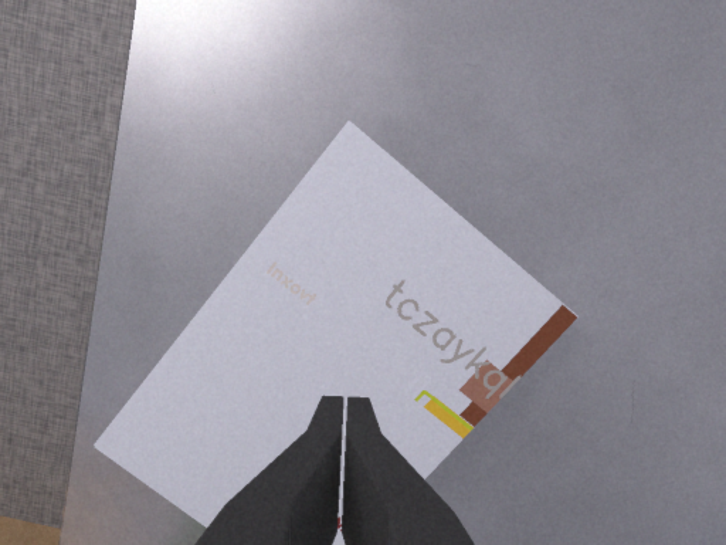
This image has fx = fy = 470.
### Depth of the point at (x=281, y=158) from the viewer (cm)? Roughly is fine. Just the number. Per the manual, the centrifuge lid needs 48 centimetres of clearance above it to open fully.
22

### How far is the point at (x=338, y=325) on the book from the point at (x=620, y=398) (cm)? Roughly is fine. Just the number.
15

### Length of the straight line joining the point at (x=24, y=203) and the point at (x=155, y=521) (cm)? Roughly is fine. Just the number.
102

